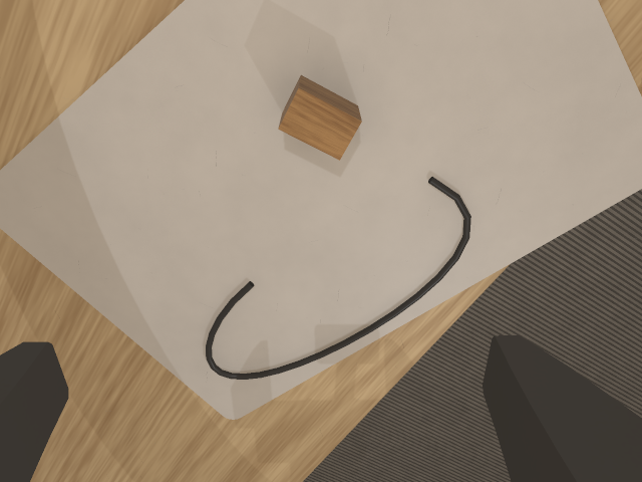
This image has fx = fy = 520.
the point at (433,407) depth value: 186.4 cm
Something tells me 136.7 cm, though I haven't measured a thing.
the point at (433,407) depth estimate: 186.4 cm
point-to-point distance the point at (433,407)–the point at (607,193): 156.8 cm
